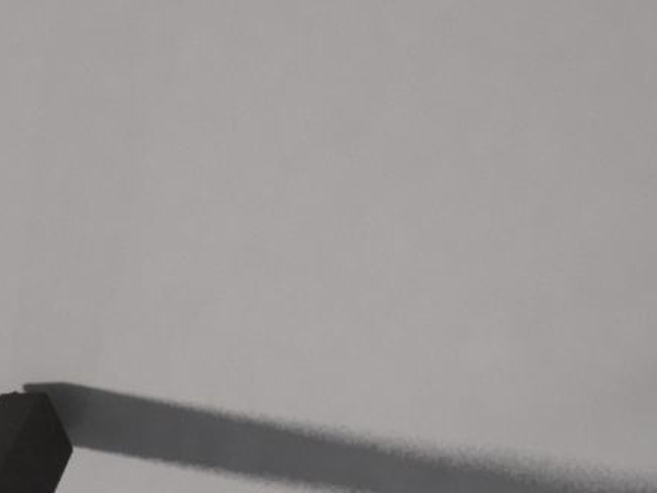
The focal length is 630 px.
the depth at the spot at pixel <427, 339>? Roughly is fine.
approx. 9 centimetres

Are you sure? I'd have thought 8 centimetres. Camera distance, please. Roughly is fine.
approx. 9 centimetres

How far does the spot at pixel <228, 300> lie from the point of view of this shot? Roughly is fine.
approx. 9 centimetres

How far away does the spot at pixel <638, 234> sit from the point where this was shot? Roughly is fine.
approx. 8 centimetres

